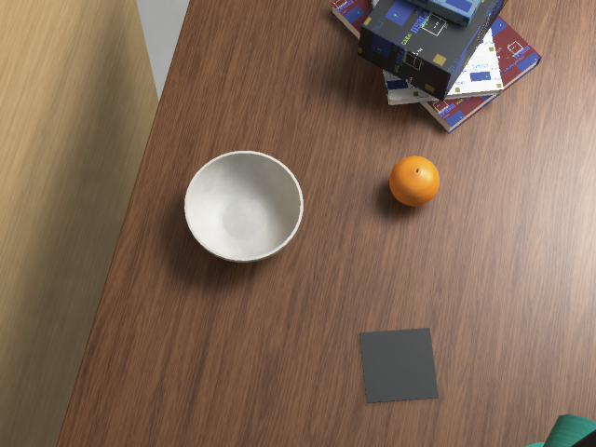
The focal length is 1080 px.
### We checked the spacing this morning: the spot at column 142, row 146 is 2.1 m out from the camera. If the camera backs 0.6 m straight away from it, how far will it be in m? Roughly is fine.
2.7

